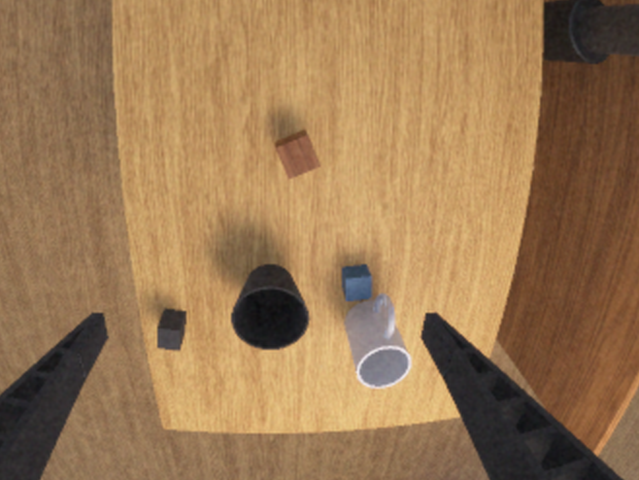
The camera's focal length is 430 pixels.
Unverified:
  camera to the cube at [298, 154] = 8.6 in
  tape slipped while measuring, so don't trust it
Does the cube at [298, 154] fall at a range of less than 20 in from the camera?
yep

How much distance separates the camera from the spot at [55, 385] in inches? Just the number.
3.2

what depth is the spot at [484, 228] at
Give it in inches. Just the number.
21.5

